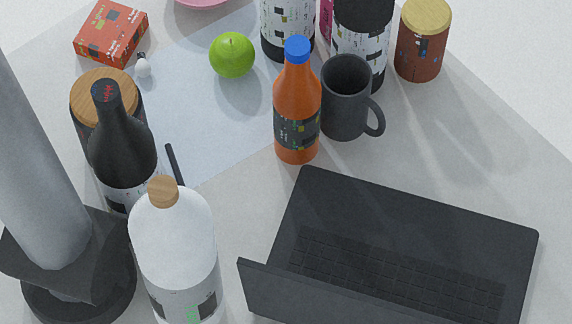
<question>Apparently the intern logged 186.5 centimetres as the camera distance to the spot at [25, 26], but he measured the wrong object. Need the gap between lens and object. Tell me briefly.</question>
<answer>Somewhere near 243.5 centimetres.</answer>
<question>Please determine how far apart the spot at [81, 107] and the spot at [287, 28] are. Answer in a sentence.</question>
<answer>They're about 29.6 centimetres apart.</answer>
